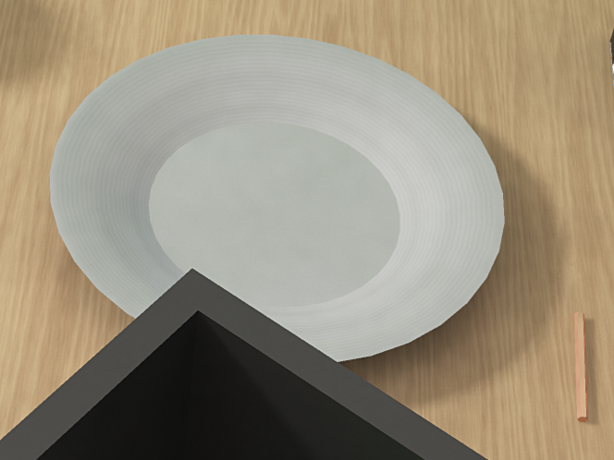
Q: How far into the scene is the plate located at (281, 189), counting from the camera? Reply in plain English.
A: About 62.3 cm.
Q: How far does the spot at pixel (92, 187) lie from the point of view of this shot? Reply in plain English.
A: I'd say 60 cm.
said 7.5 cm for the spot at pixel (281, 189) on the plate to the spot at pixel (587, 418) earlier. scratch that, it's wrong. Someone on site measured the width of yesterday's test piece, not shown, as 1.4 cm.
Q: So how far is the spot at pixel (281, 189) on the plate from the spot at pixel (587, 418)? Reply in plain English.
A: Straight line: 14.3 cm.
